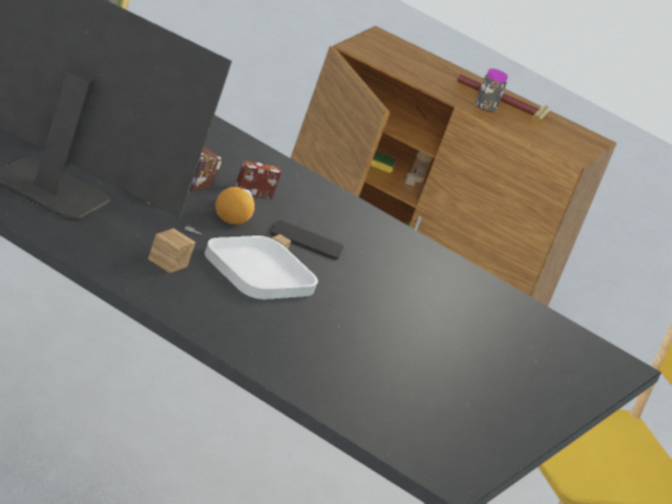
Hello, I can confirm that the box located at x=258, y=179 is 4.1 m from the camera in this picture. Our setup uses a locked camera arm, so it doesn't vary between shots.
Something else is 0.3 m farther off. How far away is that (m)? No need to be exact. 4.4 m
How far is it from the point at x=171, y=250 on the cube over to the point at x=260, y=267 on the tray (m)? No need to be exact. roughly 0.2 m
